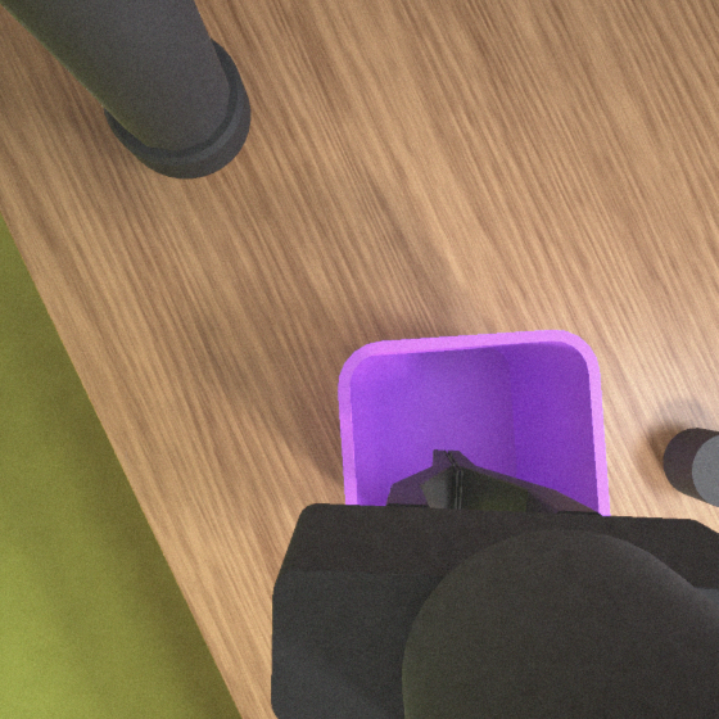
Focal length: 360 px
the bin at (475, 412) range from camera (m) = 0.248
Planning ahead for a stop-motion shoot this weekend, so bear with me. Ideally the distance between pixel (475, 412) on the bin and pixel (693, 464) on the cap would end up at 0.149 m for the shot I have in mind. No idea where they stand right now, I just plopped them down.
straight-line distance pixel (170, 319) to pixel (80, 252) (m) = 0.076
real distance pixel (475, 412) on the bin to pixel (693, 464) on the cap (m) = 0.141
